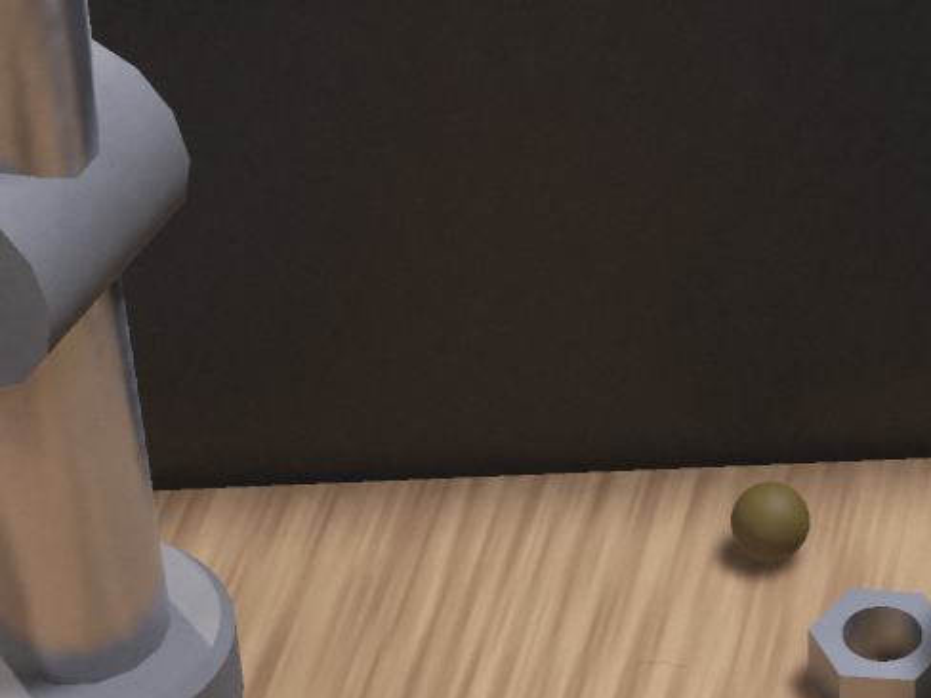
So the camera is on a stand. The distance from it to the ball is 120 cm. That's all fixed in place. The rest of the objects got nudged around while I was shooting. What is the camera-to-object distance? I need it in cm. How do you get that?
Depth ≈ 120.0 cm (from the question)
Answer: 120.0 cm
